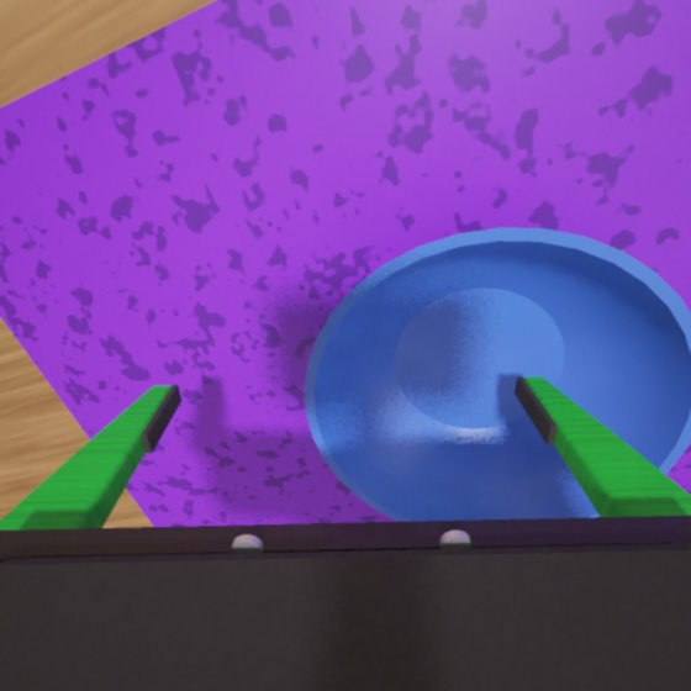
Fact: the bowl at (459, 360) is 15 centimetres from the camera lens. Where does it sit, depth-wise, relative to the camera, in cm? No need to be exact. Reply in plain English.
The distance from the camera to the bowl at (459, 360) is 15 centimetres.

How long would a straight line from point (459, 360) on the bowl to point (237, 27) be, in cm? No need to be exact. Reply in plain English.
Taking depth into account, point (459, 360) on the bowl and point (237, 27) are 12 centimetres apart.

